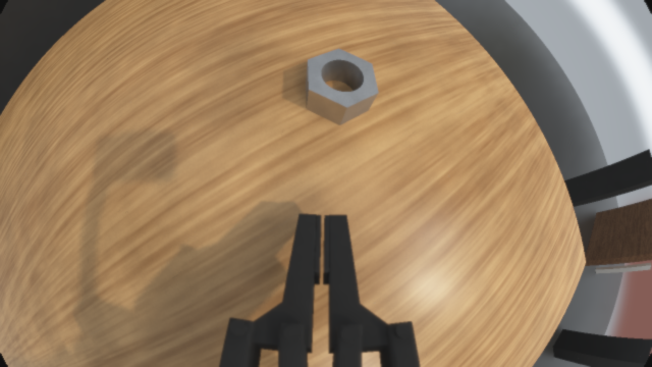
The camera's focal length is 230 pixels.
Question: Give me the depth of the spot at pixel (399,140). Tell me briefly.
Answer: That's 0.135 m.

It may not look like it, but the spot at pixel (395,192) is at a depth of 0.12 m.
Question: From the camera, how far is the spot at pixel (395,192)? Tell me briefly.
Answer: You said it's 0.12 m.

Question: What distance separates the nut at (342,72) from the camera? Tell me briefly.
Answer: The depth is 0.124 m.

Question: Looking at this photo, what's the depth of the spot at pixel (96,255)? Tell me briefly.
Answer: 0.085 m from the camera.

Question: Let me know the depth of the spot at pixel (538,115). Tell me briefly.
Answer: The depth is 1.265 m.

